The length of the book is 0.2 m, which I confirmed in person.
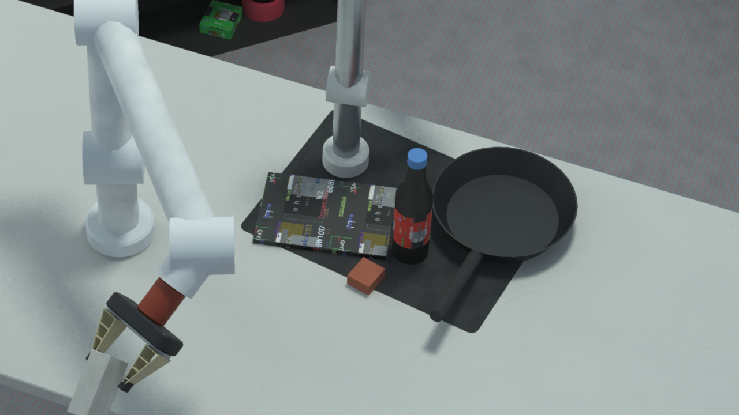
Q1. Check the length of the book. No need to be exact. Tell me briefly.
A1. It's 0.2 m long.

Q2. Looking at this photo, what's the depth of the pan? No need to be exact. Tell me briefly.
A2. It's 3 m away.

